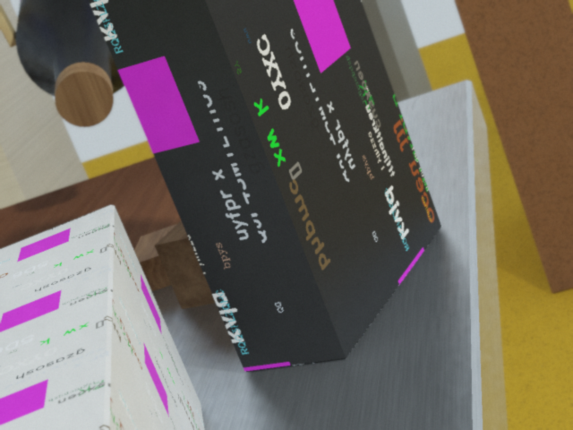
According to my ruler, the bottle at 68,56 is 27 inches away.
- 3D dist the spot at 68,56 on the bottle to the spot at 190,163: 13 inches.
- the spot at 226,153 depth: 15 inches.
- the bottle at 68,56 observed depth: 27 inches.
